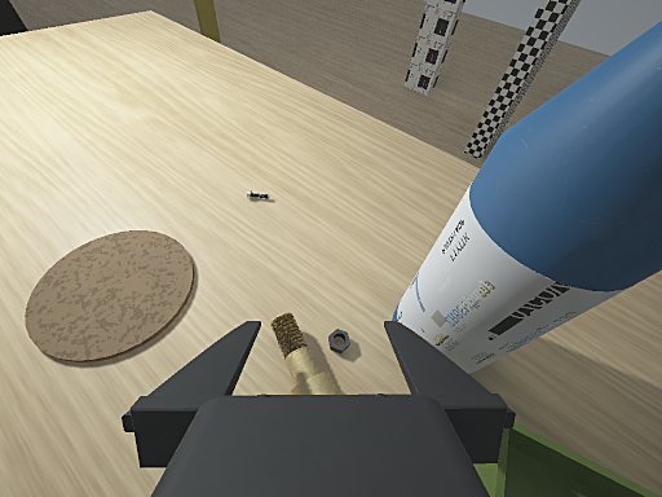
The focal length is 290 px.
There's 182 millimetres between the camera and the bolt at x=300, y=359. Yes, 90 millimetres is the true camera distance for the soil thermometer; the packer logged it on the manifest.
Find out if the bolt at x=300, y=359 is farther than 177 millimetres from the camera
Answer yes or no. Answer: yes
